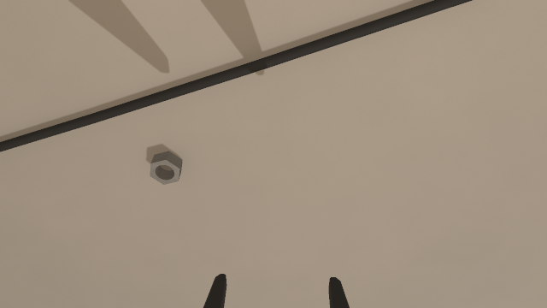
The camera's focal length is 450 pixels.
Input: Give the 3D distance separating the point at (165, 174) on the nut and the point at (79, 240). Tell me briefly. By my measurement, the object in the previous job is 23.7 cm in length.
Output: Just about 7.3 cm.
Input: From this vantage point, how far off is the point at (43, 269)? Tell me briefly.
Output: Close to 25.2 cm.
